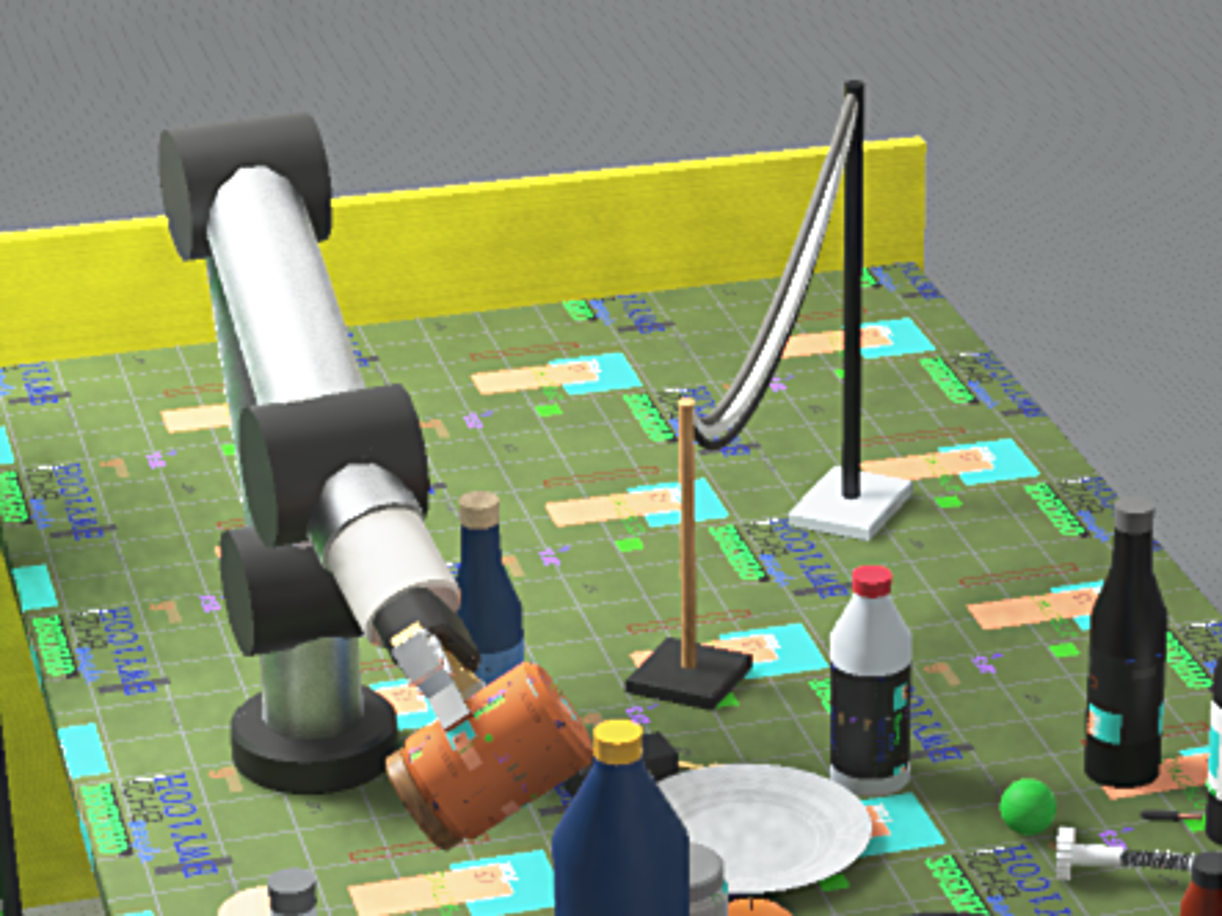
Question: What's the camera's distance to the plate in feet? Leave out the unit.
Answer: 9.7

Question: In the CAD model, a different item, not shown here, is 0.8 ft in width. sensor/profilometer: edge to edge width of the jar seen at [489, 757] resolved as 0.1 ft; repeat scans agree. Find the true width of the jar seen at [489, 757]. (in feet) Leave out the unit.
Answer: 0.1

